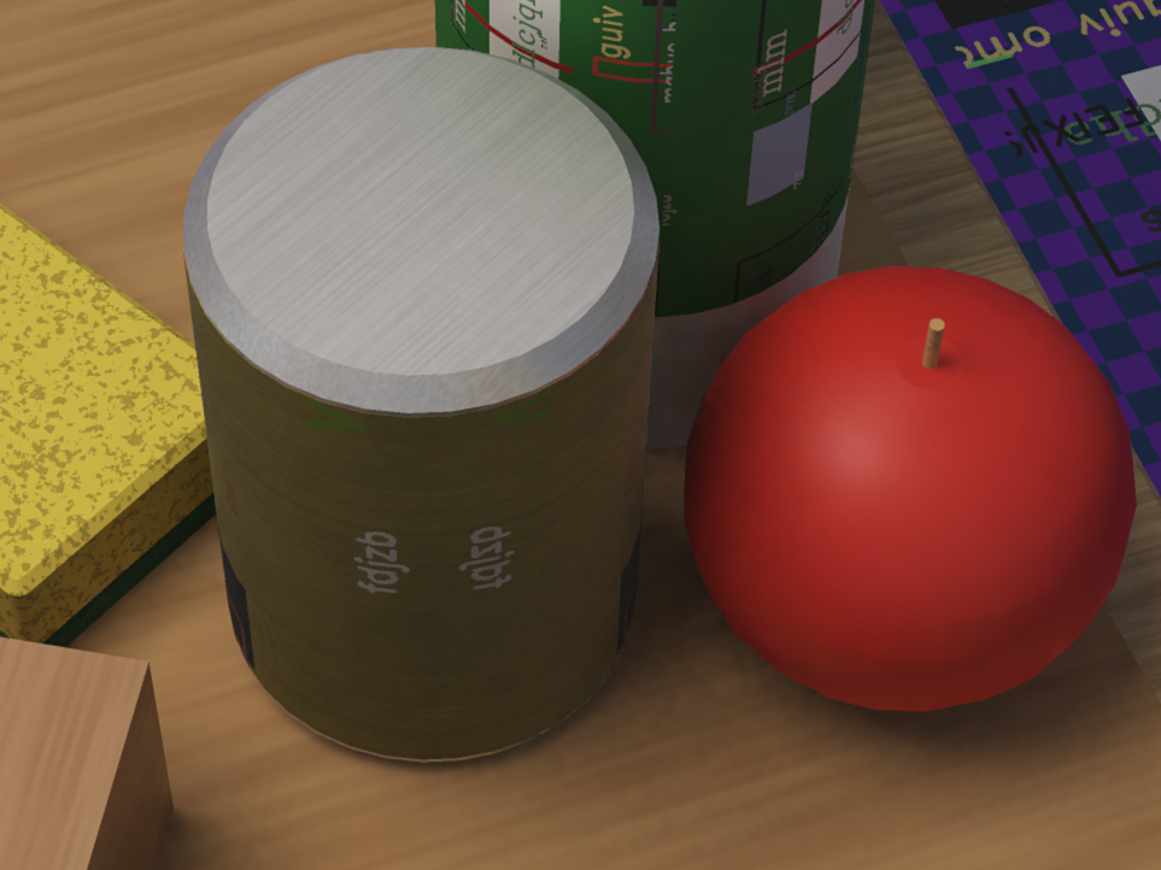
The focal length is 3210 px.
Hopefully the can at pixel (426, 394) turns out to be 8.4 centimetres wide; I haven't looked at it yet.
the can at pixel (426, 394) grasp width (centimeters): 7.1
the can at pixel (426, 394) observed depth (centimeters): 47.7
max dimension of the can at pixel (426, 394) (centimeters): 12.6
